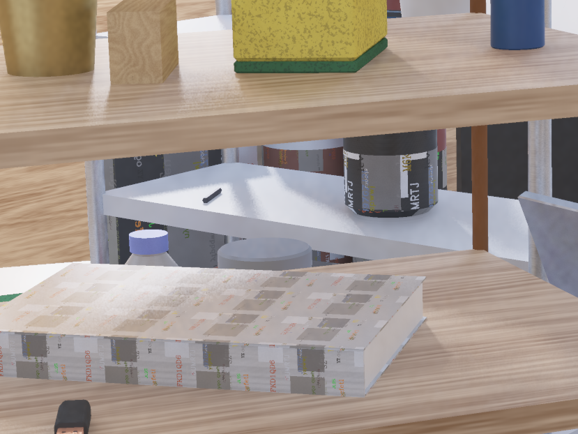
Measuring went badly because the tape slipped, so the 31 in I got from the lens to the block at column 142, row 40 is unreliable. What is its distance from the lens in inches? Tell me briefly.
The camera is 36.6 in from the block at column 142, row 40.
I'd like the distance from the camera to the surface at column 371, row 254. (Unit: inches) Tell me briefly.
54.1 in.
